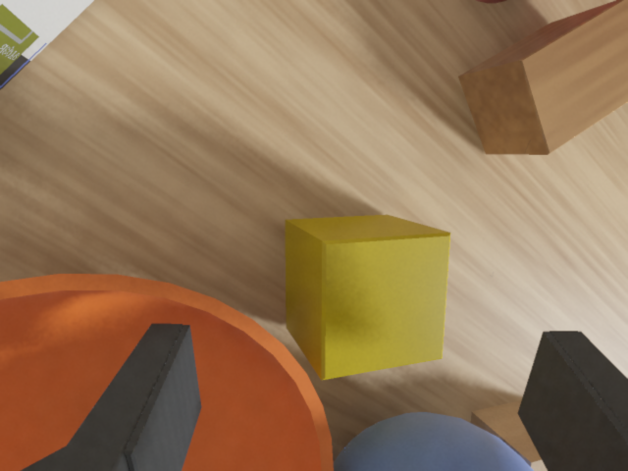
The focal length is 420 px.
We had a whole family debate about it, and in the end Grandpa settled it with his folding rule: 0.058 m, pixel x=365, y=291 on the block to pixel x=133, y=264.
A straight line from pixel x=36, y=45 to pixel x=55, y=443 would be 0.092 m long.
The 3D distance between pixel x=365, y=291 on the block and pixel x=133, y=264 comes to 0.058 m.
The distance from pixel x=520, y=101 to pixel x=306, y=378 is 0.088 m.
